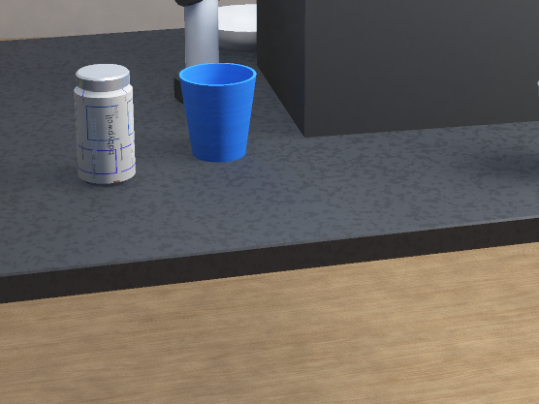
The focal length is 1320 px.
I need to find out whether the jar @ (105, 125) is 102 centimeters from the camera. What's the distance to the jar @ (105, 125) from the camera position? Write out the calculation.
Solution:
Actual span ≈ 6.0 cm
Edge pixels: (76, 126), (133, 124)
Span in pixels = √((133 − 76)² + (126 − 124)²) = 57 px
Depth = focal length × actual span / span in pixels = 1320 × 6.0 / 57 = 138.9 cm
